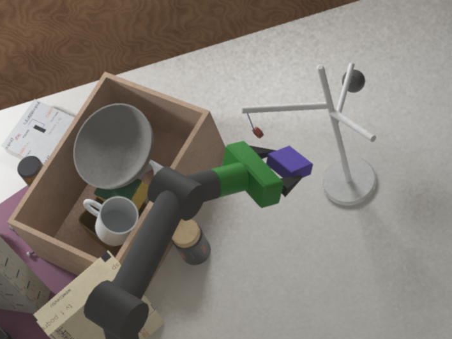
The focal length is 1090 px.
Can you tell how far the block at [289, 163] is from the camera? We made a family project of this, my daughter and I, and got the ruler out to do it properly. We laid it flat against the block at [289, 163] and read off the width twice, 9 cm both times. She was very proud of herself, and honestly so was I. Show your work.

Real size ≈ 9.0 cm (your figure)
Edge pixels: (273, 152), (305, 176)
Size in pixels = √((305 − 273)² + (176 − 152)²) = 40 px
Depth = focal length × real size ÷ size in pixels = 1090 × 9.0 ÷ 40 = 245.2 cm
